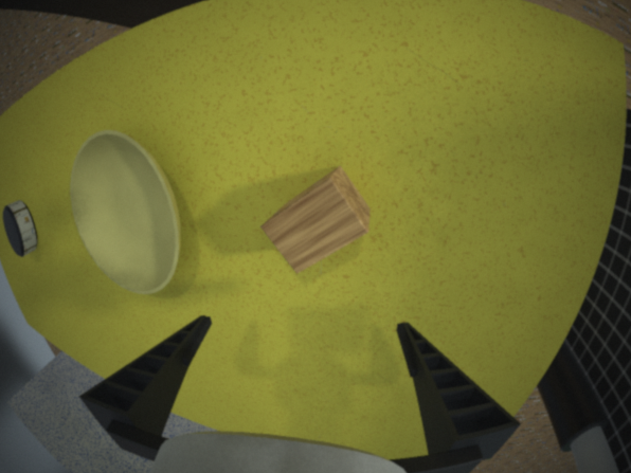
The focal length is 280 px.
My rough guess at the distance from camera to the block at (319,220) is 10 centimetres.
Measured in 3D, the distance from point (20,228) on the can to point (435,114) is 50.7 centimetres.
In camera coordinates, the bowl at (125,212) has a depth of 21.4 centimetres.
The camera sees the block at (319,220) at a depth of 13.9 centimetres.
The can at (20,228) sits 24.7 centimetres from the camera.
